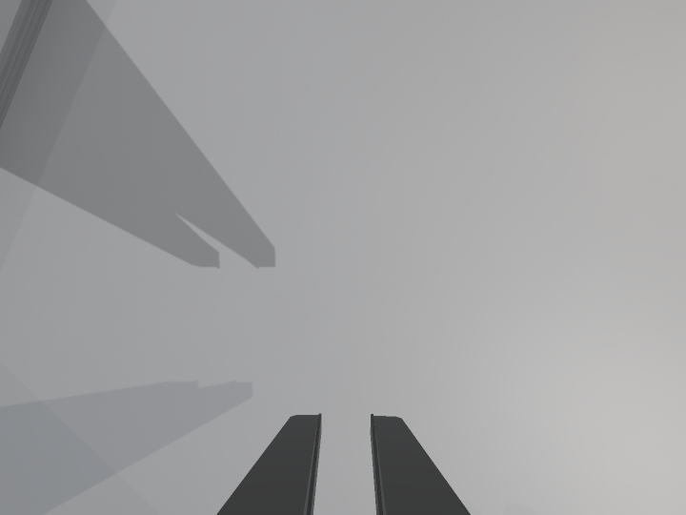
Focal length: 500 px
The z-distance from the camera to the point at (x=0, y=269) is 14.6 cm.
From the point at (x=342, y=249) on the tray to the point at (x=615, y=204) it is 8 cm.
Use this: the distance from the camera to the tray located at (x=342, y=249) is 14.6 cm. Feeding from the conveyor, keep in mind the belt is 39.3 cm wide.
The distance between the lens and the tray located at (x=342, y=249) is 14.6 cm.
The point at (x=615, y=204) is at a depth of 14.4 cm.
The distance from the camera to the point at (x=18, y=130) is 13.9 cm.
